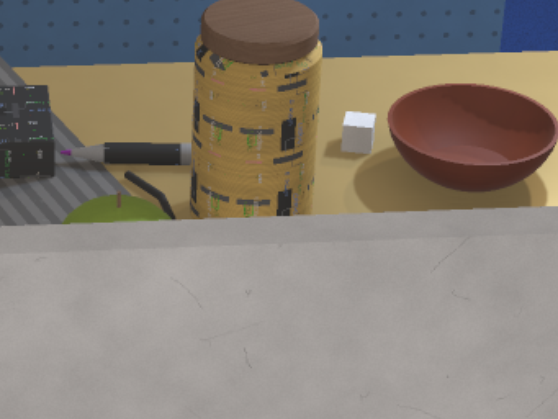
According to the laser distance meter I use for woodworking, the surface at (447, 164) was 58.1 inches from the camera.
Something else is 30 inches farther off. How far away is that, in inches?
88.1
